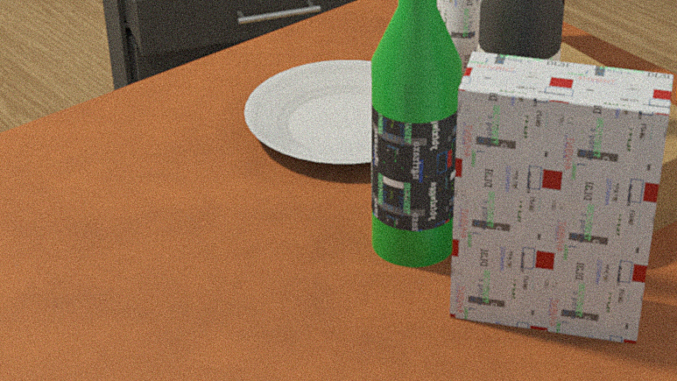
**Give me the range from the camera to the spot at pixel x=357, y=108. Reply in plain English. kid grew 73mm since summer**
It's roughly 1382mm from the lens.

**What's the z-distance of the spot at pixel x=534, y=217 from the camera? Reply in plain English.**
Depth: 1023mm.

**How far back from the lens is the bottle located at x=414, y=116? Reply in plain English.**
The bottle located at x=414, y=116 sits about 1072mm away.

